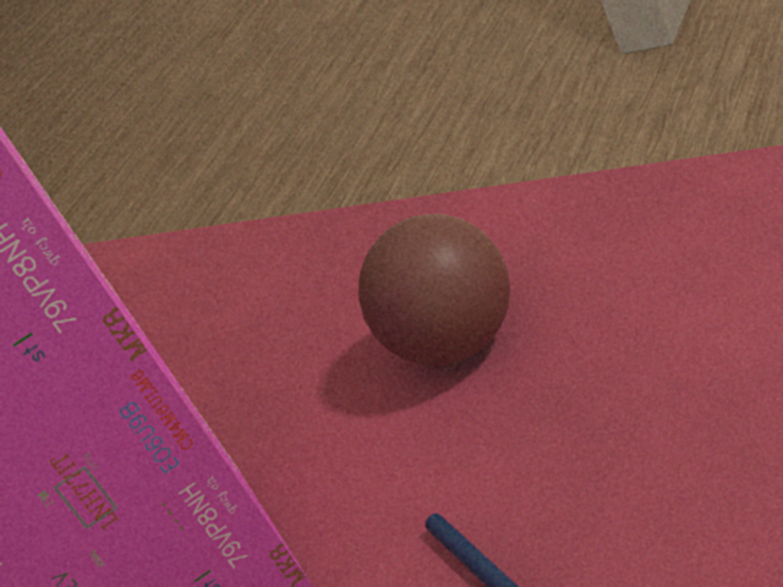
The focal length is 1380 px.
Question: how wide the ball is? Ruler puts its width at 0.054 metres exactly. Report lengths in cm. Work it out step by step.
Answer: Actual size ≈ 5.4 cm (as stated)
There's nothing to calculate: the width is 5.4 cm.
